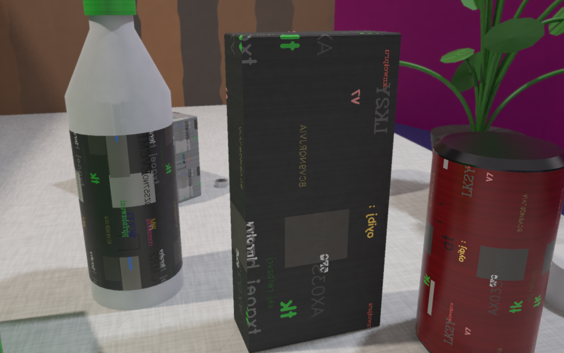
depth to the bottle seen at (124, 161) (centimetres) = 29.9
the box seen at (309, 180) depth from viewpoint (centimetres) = 26.7
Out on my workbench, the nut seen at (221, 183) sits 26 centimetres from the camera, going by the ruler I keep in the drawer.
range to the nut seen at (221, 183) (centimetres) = 26
